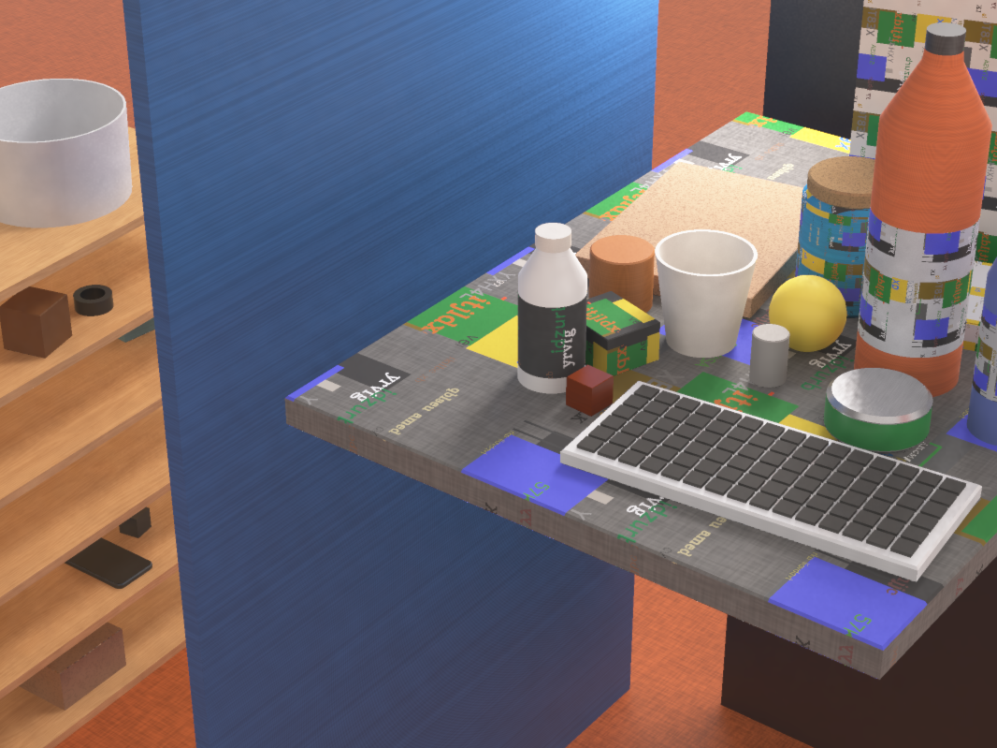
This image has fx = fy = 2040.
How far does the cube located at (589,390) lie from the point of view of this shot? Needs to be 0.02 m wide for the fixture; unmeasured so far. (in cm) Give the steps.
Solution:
Actual span ~ 3.9 cm
Endpoints: (566, 390), (613, 390)
Span in the image = 613 - 566 = 47 px
Depth = focal length * actual span / span in the image = 2040 * 3.9 / 47 = 169.3 cm
